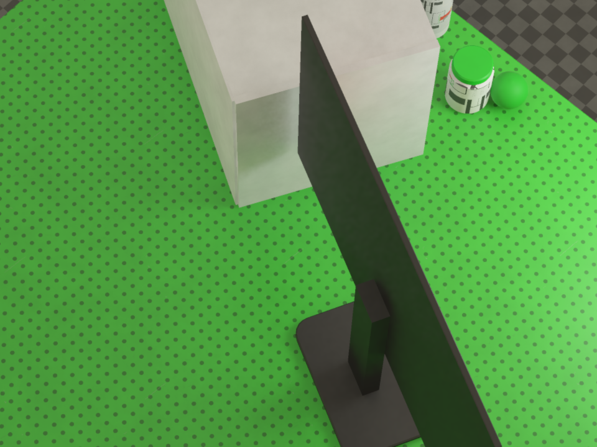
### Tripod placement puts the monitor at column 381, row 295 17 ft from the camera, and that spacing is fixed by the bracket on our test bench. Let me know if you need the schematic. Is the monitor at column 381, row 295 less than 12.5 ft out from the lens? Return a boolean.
false

